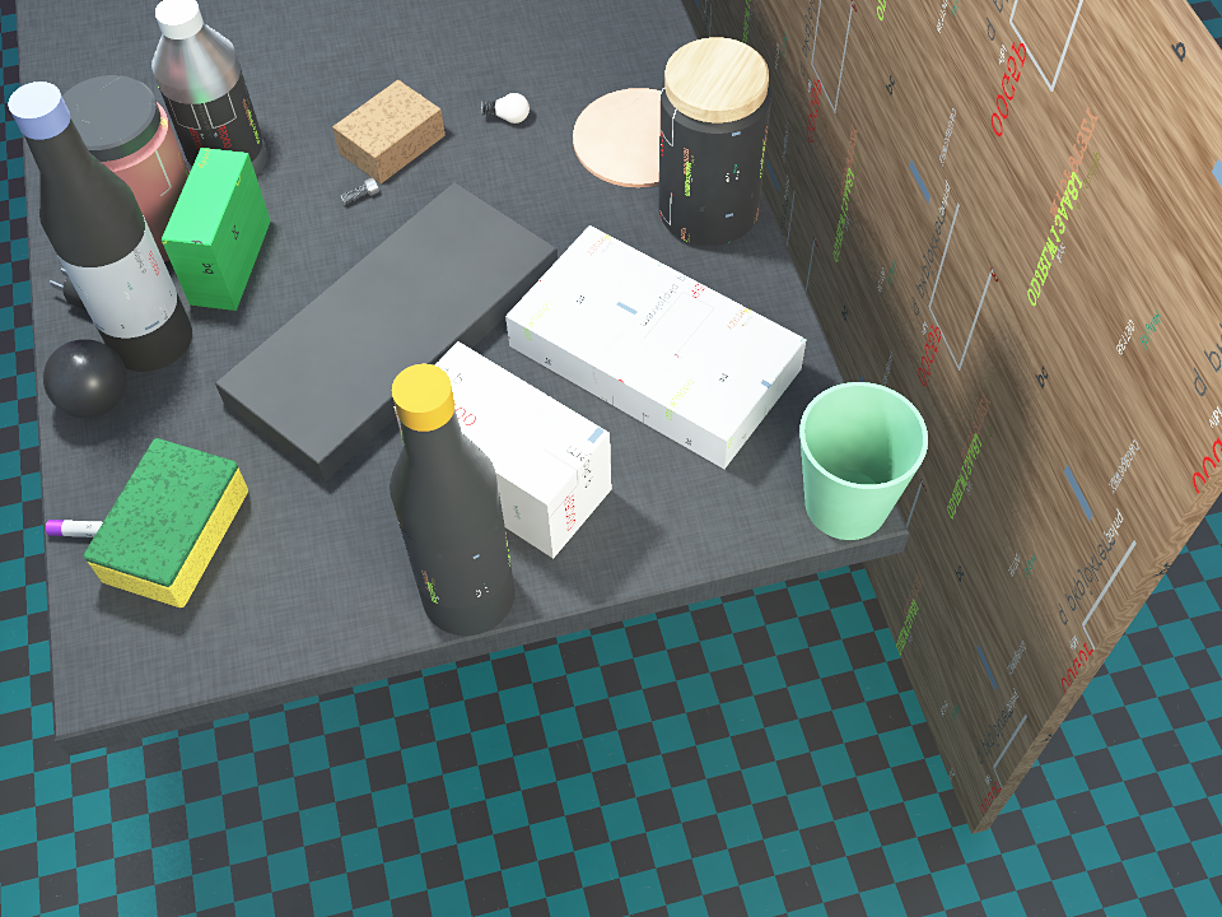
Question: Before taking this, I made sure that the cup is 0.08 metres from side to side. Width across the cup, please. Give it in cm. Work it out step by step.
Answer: Real span = 8.0 cm (given)
There's nothing to calculate: the width is 8.0 cm.
